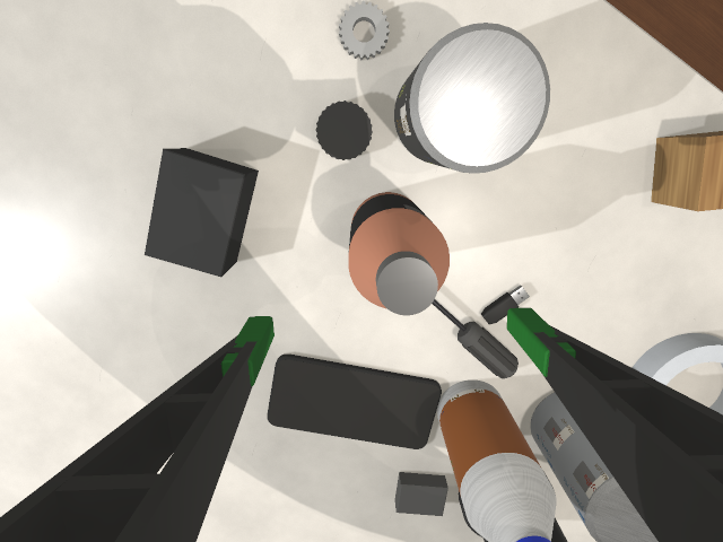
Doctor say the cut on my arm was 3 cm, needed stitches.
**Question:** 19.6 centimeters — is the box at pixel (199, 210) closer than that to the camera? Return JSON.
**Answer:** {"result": false}

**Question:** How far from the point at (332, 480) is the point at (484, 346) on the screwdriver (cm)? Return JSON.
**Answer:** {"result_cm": 20.5}

